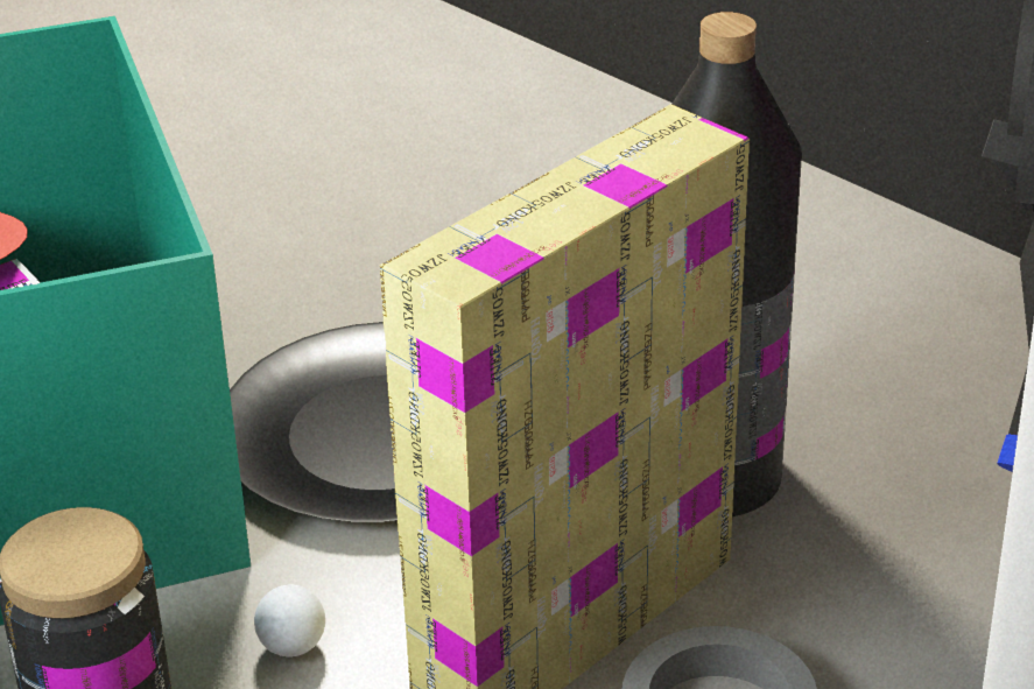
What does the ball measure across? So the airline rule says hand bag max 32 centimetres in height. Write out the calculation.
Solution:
Depth: about 118.3 cm
Opposite edges: (254, 620), (325, 620)
Size in pixels = 325 - 254 = 71 px
Focal length: about 2140 px
Physical size = depth * size in pixels / focal length = 118.3 * 71 / 2140 = 3.9 cm
